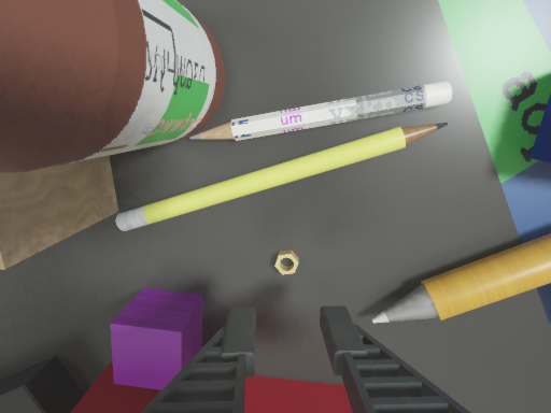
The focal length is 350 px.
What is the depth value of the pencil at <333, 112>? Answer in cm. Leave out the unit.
13.6
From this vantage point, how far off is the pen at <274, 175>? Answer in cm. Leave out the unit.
14.4
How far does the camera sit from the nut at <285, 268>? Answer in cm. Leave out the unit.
16.1
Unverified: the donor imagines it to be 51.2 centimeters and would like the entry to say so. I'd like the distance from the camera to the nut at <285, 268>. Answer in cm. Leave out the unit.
16.1
